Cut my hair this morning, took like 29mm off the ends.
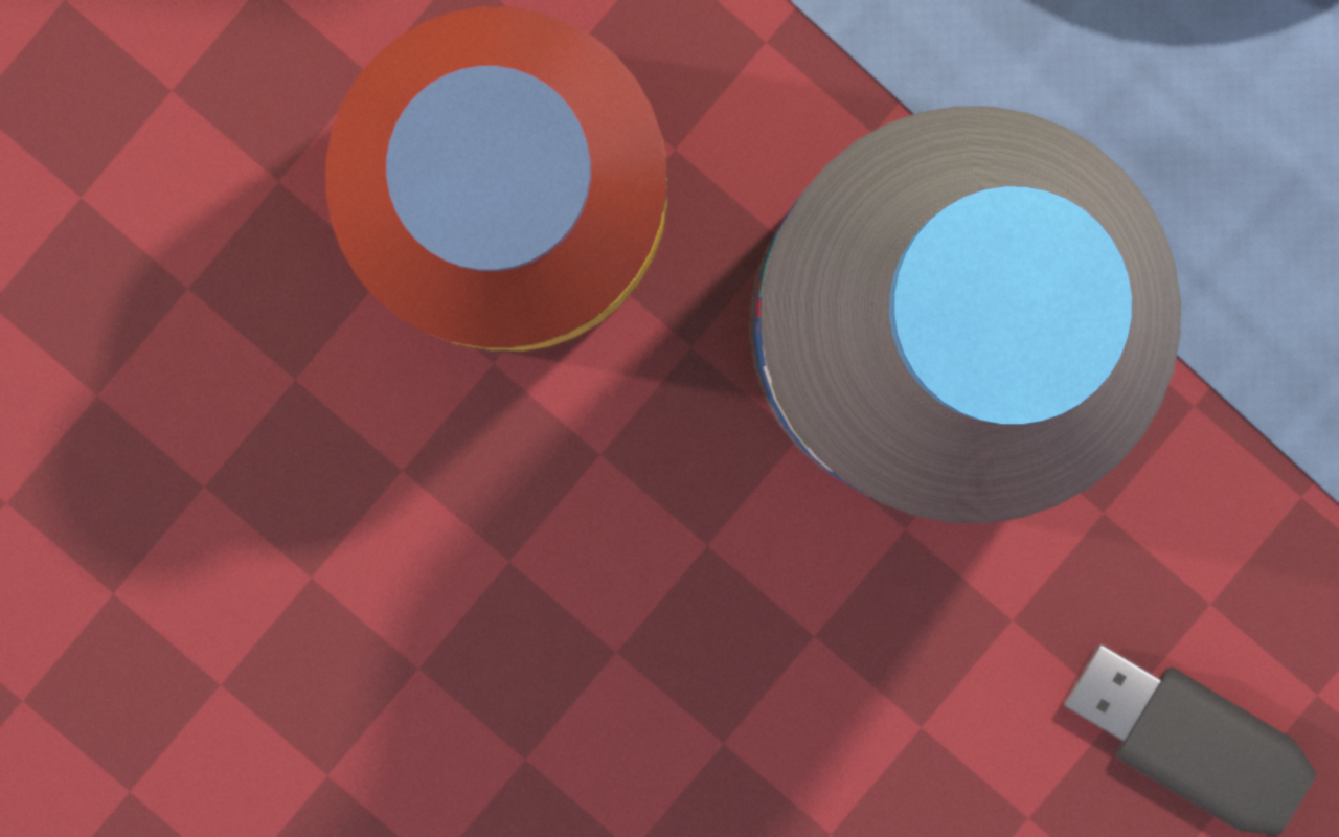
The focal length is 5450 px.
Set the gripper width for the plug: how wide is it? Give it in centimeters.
1.8

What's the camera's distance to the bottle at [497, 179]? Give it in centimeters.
80.2

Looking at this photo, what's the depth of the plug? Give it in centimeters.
91.2

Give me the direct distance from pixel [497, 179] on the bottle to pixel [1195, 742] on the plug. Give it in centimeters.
18.2

